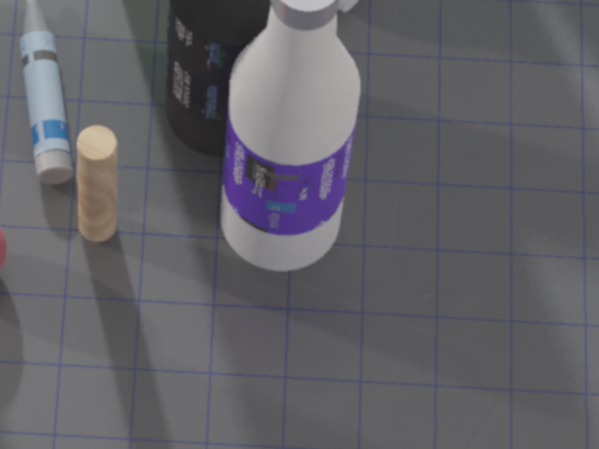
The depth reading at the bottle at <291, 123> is 4 feet.
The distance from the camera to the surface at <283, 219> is 5 feet.
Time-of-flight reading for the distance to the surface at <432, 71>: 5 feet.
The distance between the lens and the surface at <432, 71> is 5 feet.
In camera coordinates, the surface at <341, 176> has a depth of 5 feet.
